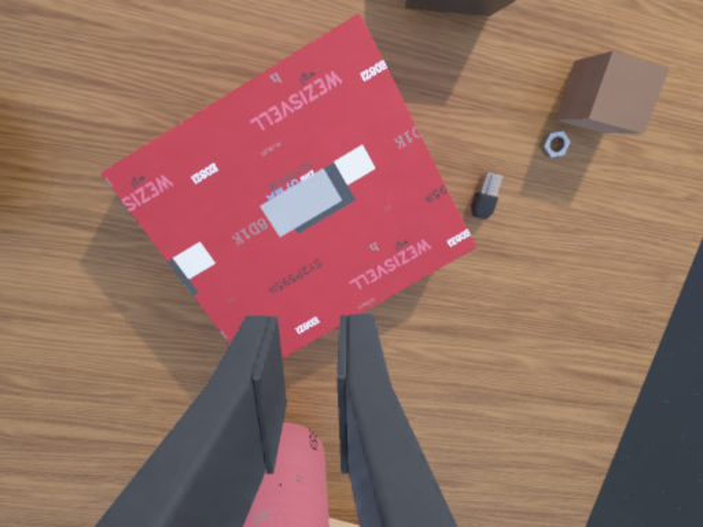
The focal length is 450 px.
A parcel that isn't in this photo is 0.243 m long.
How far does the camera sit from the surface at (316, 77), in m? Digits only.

0.245

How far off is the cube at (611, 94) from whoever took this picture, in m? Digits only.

0.273

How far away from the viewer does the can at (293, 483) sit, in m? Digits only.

0.296

